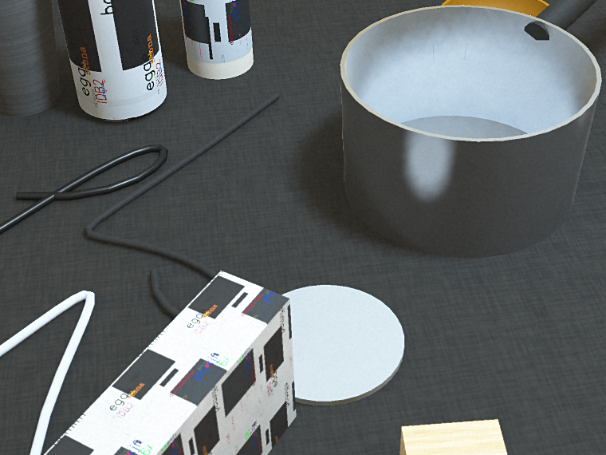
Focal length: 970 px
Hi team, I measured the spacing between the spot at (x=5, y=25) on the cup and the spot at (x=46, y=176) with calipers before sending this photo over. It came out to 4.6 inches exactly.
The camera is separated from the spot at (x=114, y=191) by 28.4 inches.
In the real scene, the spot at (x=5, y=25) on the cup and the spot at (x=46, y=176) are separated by 4.6 inches, point to point.
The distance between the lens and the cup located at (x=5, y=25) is 29.2 inches.
